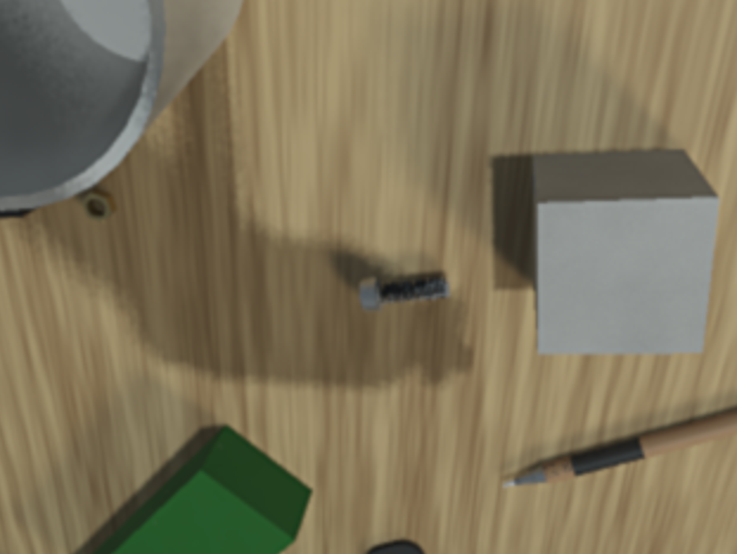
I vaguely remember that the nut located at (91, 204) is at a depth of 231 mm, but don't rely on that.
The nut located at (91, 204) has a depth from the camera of 284 mm.
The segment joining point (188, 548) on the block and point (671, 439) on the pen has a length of 193 mm.
